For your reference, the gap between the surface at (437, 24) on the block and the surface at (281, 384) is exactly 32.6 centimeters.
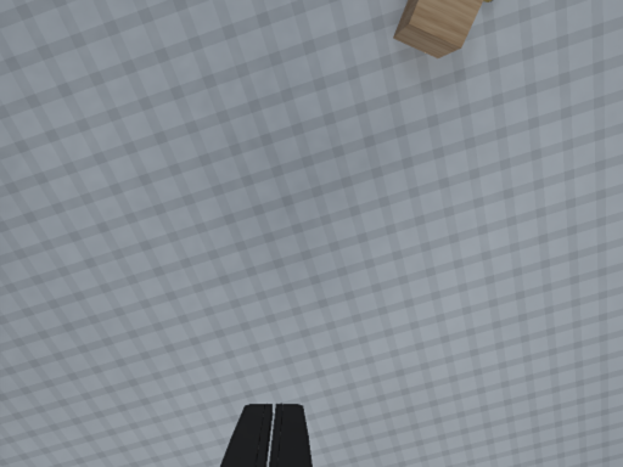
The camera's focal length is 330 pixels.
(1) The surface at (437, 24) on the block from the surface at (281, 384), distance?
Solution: 32.6 centimeters
